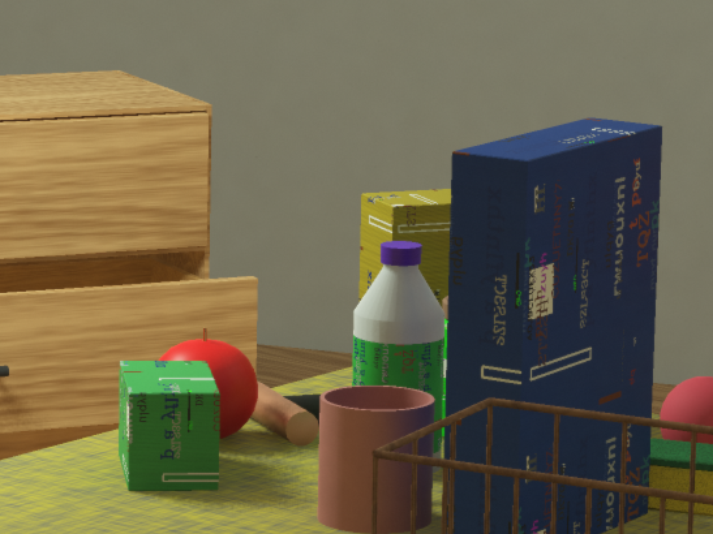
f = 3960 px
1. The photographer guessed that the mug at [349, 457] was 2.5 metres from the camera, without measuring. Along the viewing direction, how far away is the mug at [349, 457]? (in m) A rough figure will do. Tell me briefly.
In camera coordinates, the mug at [349, 457] has a depth of 2.7 metres.
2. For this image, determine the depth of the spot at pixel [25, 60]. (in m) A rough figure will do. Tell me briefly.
The z-distance from the camera to the spot at pixel [25, 60] is 6.6 metres.
